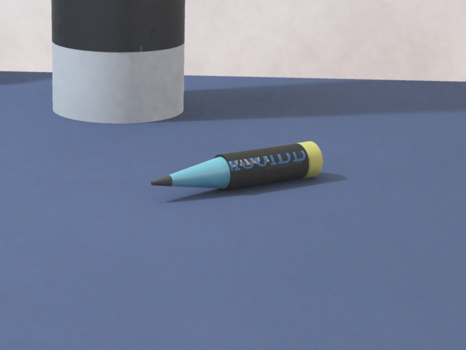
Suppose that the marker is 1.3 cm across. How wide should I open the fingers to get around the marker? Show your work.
Actual span = 1.3 cm (your figure)
So the width is 1.3 cm.
